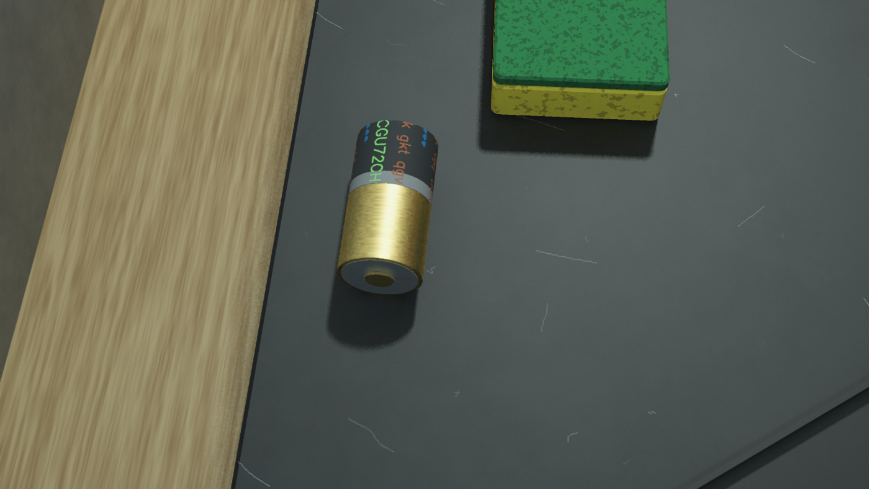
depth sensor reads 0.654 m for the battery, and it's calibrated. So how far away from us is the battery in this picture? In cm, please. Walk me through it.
Distance from the camera = 65.4 cm (as stated)
No estimate is needed, so the answer is 65.4 cm.
